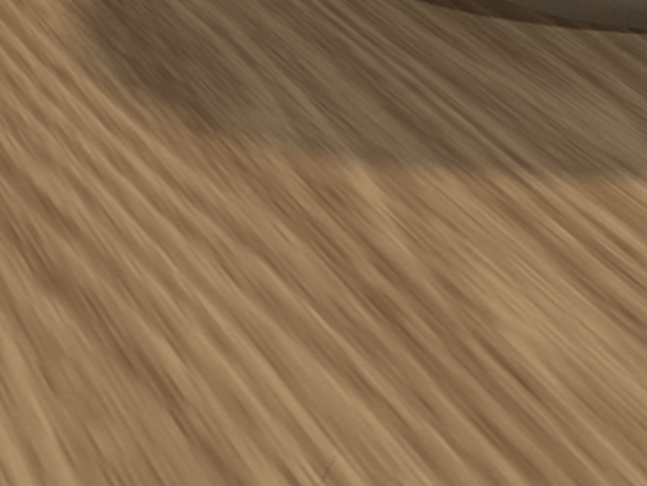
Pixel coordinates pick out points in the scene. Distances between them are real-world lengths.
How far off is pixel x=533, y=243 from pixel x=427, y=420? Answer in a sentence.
In the real scene, pixel x=427, y=420 and pixel x=533, y=243 are separated by 48 millimetres, point to point.
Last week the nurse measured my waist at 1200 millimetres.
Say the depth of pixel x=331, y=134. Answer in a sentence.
The distance between the lens and pixel x=331, y=134 is 313 millimetres.
